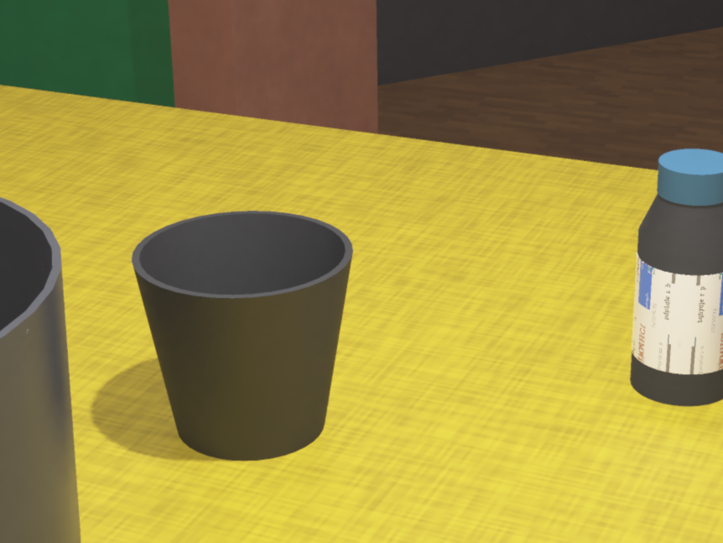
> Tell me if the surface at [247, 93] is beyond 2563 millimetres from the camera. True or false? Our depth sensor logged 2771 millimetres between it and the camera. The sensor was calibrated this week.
true
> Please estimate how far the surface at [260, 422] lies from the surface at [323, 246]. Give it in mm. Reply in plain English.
I get 103 millimetres.
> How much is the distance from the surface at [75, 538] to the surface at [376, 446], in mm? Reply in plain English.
181 millimetres
